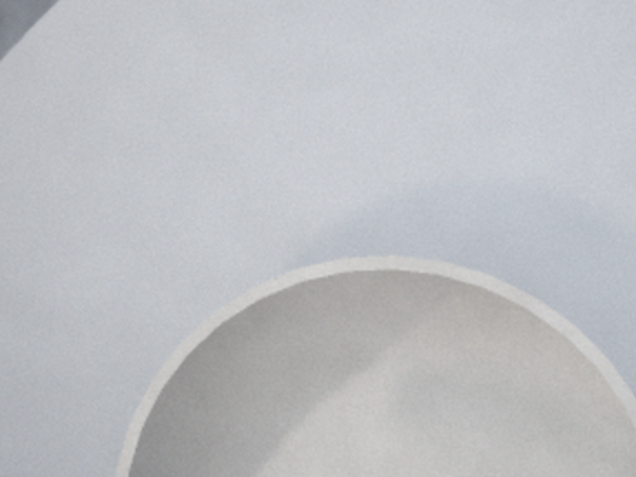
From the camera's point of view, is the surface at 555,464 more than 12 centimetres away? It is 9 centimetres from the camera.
No

